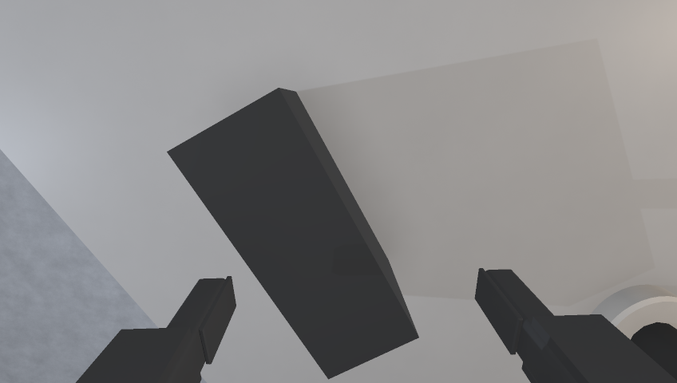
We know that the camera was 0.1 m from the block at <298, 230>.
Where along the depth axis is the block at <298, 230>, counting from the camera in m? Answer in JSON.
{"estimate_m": 0.1}

